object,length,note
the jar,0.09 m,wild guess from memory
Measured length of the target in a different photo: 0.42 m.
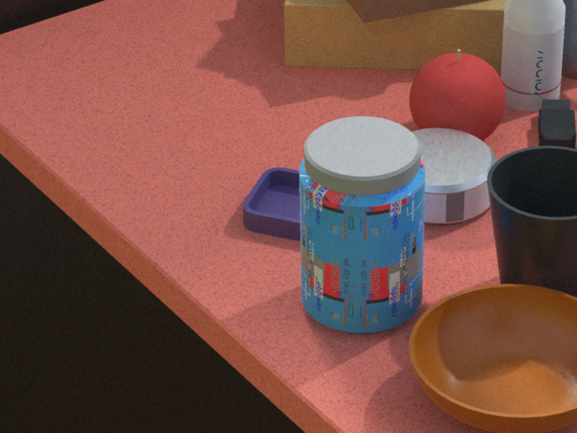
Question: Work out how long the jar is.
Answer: Maybe 0.15 m.

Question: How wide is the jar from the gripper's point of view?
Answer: 0.08 m wide.

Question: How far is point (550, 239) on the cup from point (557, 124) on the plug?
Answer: Roughly 0.24 m in a straight line.

